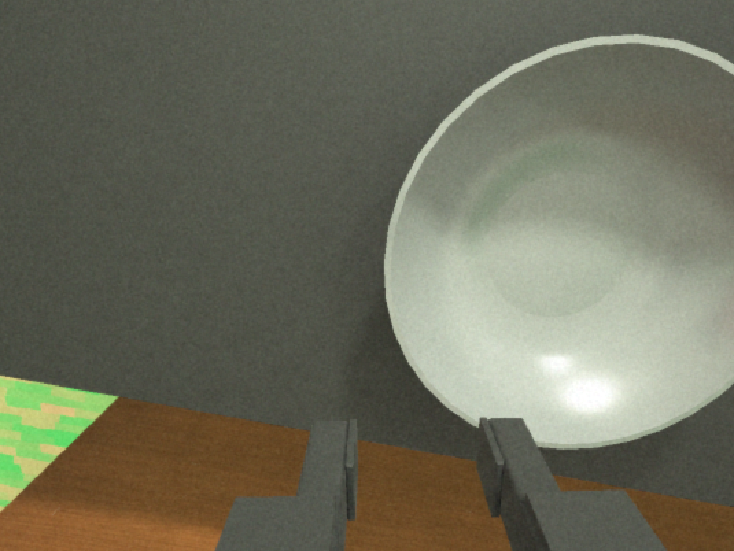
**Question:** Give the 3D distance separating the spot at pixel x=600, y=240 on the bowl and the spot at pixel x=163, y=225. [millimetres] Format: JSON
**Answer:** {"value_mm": 238}

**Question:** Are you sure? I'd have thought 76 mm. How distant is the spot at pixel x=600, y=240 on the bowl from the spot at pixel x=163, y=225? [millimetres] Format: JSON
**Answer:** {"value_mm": 238}

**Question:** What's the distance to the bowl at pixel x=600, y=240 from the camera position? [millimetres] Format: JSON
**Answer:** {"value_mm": 247}

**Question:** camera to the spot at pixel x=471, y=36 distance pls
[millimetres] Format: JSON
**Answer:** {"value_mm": 225}

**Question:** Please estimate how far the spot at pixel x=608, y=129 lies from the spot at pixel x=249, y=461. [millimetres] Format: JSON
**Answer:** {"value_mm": 476}

